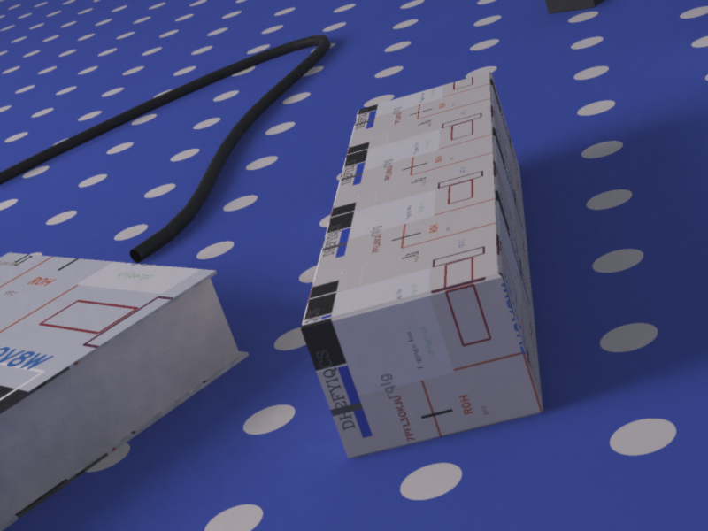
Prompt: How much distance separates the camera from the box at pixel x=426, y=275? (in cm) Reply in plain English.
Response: The z-distance from the camera to the box at pixel x=426, y=275 is 33.5 cm.

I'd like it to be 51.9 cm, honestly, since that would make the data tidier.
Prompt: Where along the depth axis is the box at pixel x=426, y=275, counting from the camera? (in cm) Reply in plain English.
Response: Relative to the camera, the box at pixel x=426, y=275 sits at a depth of 33.5 cm.

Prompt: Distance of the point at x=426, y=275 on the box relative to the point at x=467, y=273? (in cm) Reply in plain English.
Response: Taking depth into account, the point at x=426, y=275 on the box and the point at x=467, y=273 are 1.2 cm apart.

